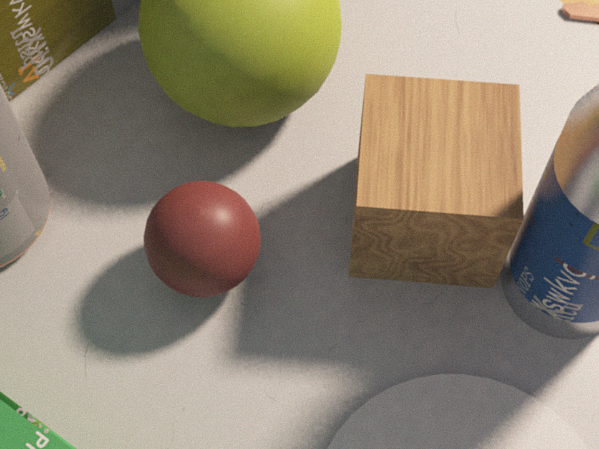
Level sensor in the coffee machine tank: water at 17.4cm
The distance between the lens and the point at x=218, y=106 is 32.1cm.
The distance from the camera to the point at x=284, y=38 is 30.7cm.
